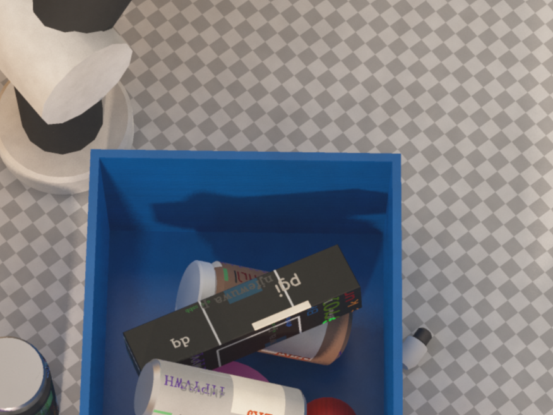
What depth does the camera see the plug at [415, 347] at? Approximately 2.24 m
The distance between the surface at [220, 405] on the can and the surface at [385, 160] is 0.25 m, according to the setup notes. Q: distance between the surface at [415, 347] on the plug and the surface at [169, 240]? Approximately 0.24 m
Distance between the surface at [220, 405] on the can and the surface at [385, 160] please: 0.25 m
